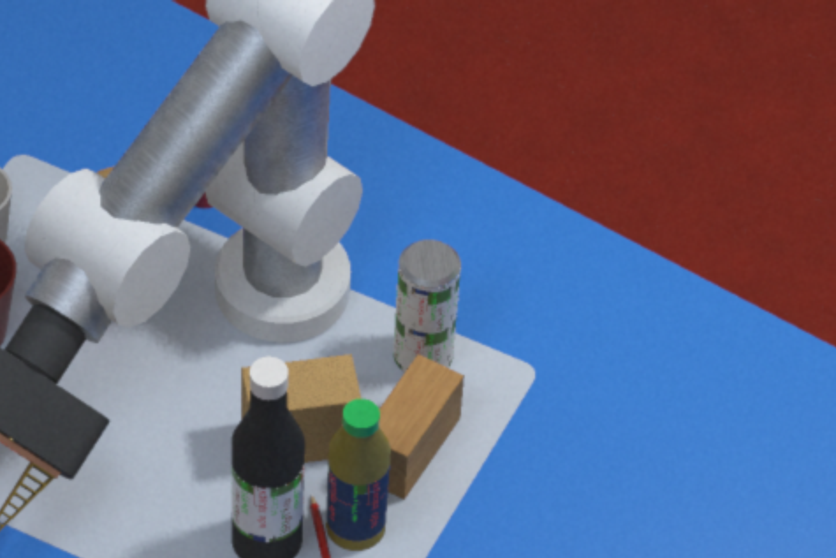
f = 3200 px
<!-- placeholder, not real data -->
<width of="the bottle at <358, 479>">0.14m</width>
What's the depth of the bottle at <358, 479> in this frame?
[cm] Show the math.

True span: about 4.9 cm
Opposite edges: (327, 473), (387, 475)
Span in the image = sqrt((387 - 327)^2 + (475 - 473)^2) = 60 px
Depth = focal length * true span / span in the image = 3200 * 4.9 / 60 = 261.3 cm
